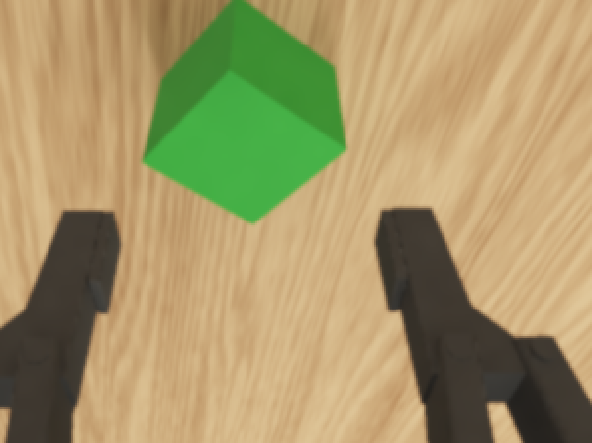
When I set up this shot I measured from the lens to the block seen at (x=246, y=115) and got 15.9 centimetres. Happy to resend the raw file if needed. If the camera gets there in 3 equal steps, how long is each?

5.3 centimetres.

